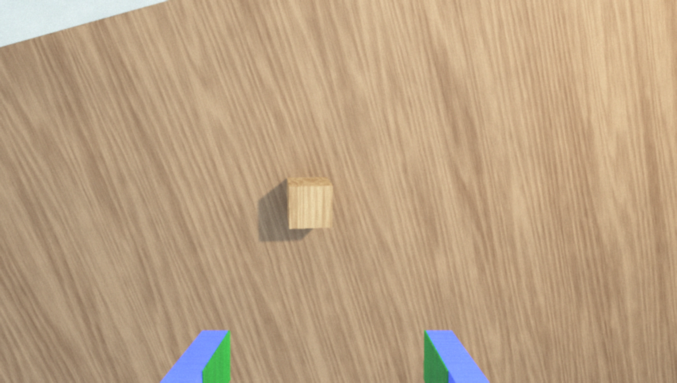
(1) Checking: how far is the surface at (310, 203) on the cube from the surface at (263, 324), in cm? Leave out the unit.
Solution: 14
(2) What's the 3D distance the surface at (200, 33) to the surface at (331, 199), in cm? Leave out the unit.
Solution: 17
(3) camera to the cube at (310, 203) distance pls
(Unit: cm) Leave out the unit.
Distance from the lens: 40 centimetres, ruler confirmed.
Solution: 40
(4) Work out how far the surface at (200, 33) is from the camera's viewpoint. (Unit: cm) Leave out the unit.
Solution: 39
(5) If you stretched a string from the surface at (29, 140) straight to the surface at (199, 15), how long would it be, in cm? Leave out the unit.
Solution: 17
